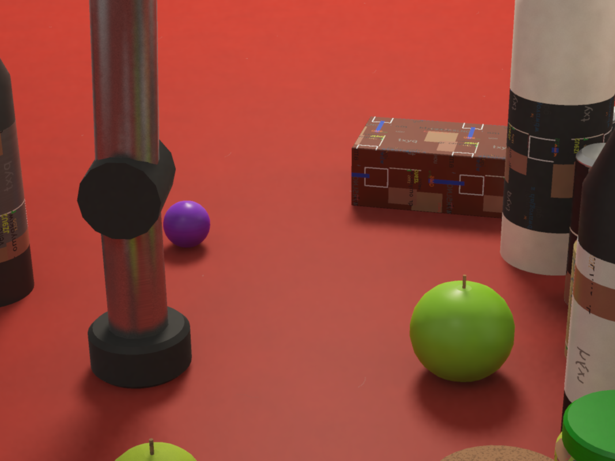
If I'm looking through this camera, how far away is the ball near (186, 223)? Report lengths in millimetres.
1097
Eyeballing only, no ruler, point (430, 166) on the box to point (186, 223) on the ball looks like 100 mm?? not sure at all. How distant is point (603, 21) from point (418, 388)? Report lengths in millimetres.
331
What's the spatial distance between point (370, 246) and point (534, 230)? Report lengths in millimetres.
154
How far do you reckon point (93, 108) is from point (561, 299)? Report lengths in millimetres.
425
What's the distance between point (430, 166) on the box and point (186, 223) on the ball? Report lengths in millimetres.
243
